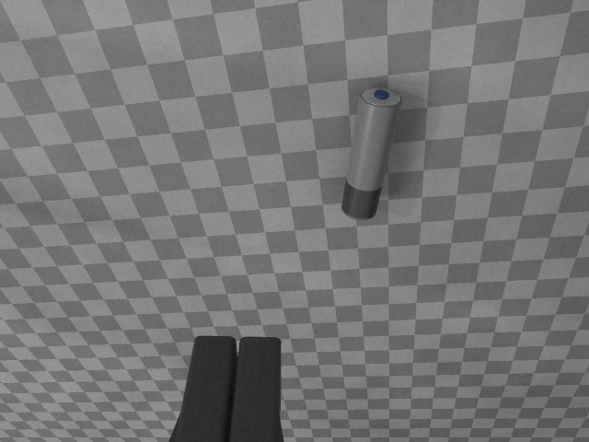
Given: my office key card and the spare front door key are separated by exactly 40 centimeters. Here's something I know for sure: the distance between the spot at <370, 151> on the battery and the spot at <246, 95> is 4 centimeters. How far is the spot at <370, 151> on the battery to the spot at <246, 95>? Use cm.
4 centimeters
